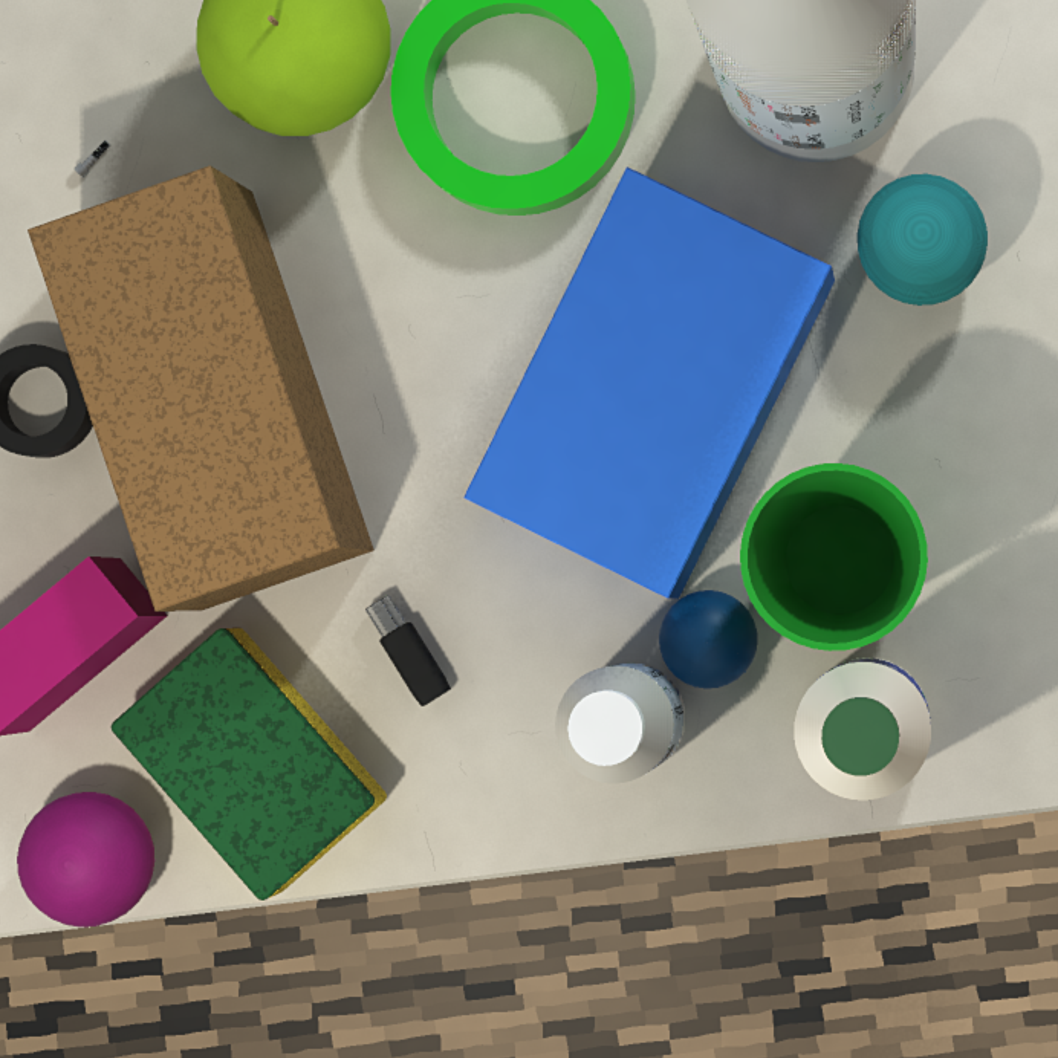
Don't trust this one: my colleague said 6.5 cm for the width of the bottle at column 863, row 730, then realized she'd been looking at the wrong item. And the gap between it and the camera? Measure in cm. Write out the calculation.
Physical size ≈ 5.4 cm
Edge pixels: (794, 728), (930, 728)
Size in the image = 930 − 794 = 136 px
Focal length ≈ 3110 px
Depth = focal length × physical size ÷ size in the image = 3110 × 5.4 ÷ 136 = 123.5 cm
